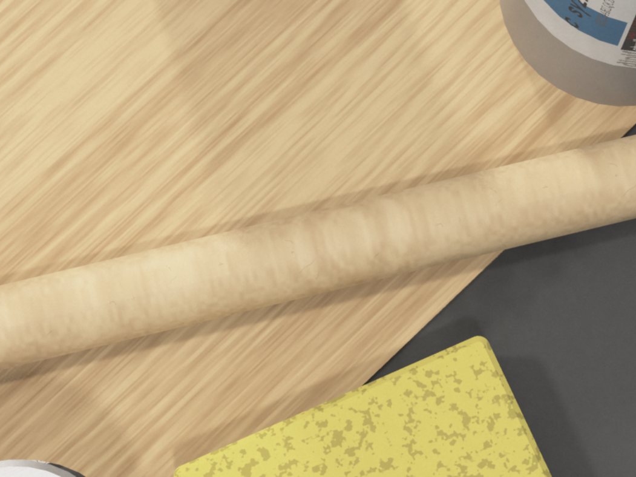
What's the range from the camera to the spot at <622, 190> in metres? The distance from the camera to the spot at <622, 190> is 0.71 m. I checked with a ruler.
0.71
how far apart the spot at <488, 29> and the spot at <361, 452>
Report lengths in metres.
0.147
